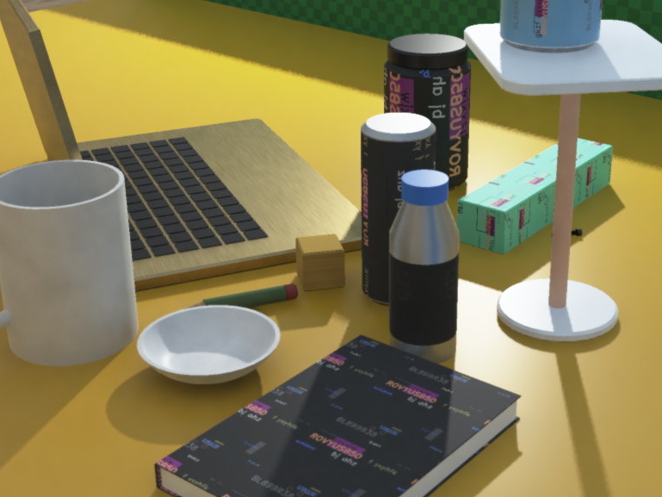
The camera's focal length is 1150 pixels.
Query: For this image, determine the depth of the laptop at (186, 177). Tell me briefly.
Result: That's 105.1 cm.
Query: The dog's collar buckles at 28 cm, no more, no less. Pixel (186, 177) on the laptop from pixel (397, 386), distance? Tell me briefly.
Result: roughly 41 cm
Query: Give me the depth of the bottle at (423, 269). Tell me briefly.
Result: Depth: 73.5 cm.
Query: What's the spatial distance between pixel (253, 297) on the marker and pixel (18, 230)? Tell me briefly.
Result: Around 18.1 cm.
